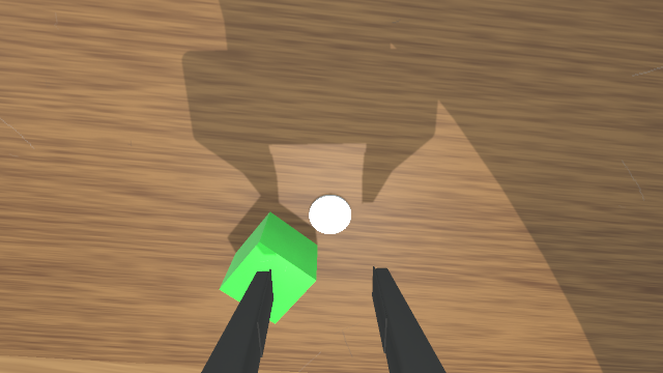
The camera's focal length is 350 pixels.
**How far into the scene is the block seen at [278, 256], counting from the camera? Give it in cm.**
17.9 cm

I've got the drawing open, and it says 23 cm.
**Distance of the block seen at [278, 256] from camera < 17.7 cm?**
nope

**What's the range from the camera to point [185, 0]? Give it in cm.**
21.9 cm

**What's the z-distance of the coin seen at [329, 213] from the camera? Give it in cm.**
26.9 cm

